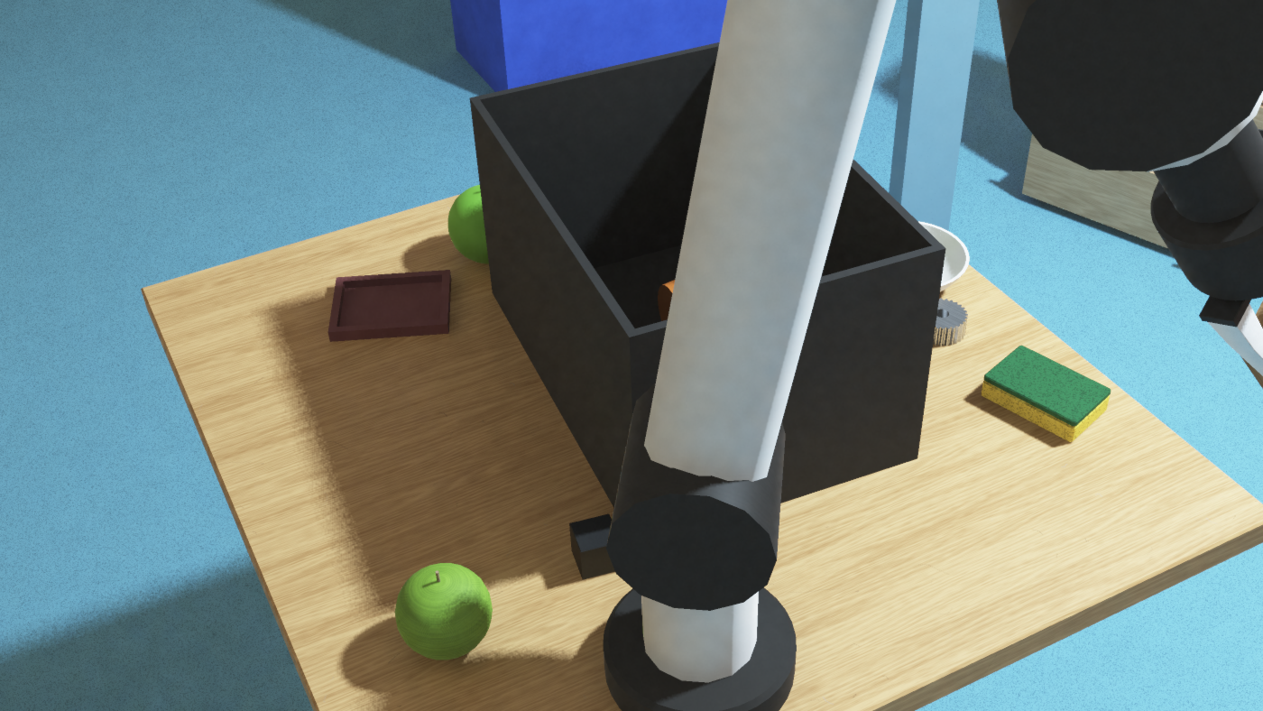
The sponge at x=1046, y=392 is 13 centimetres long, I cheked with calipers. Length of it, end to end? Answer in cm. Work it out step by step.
True span ≈ 13.0 cm, as given
There's nothing to calculate: the length is 13.0 cm.
